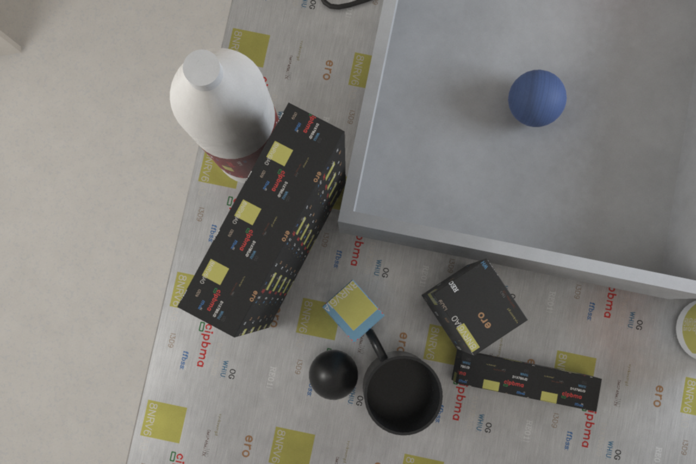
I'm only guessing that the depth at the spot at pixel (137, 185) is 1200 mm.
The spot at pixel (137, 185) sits 1615 mm from the camera.
